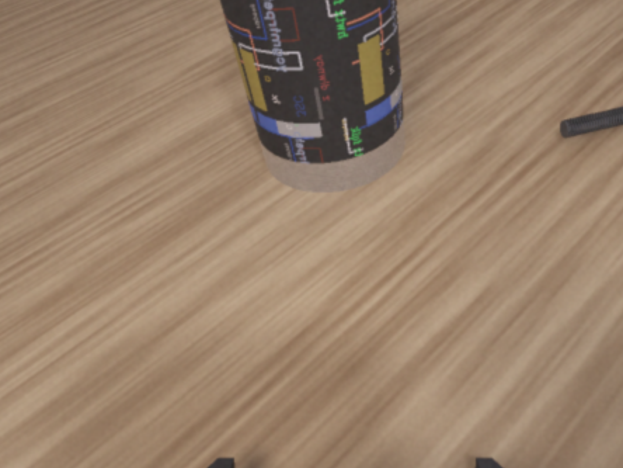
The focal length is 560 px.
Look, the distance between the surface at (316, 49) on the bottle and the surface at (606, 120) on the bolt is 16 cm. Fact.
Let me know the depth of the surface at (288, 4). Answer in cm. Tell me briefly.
It's 23.4 cm away.
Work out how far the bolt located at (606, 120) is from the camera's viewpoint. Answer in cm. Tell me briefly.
Depth: 28.7 cm.
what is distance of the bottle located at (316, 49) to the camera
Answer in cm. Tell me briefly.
The depth is 24.5 cm.
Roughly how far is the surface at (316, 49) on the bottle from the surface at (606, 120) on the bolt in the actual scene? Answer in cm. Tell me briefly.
16 cm, as you mentioned.
